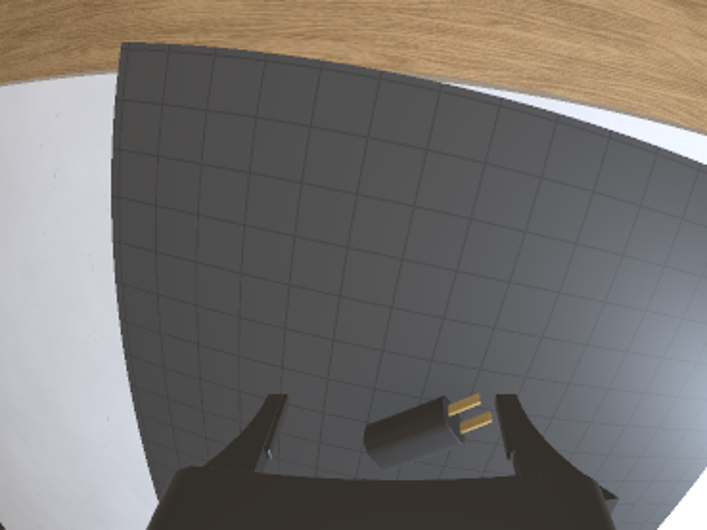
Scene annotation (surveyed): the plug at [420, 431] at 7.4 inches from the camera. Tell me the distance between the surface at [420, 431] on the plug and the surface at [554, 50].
34.1 inches
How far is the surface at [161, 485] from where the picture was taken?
10.8 inches
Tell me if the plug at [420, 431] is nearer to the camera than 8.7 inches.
Yes
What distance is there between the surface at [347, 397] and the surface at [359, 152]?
4.6 inches
